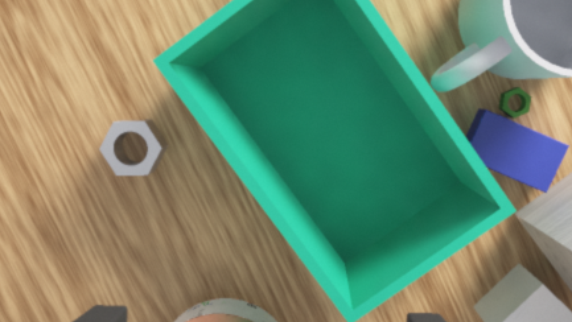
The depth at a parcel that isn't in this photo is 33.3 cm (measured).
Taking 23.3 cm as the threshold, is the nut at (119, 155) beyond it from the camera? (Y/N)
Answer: Y.
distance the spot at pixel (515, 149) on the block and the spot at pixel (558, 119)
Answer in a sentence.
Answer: The distance from the spot at pixel (515, 149) on the block to the spot at pixel (558, 119) is 3.8 cm.
